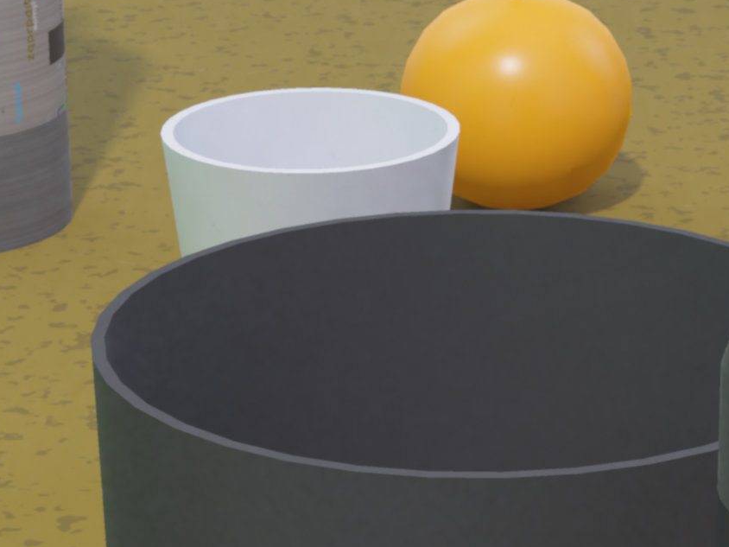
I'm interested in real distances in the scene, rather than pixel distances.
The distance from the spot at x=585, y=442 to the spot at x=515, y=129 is 27.3 centimetres.
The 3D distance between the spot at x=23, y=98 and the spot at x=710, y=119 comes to 28.4 centimetres.
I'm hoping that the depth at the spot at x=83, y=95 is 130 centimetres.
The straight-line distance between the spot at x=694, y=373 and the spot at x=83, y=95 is 51 centimetres.
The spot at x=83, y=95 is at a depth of 122.1 centimetres.
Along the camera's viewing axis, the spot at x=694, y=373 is 75.6 centimetres out.
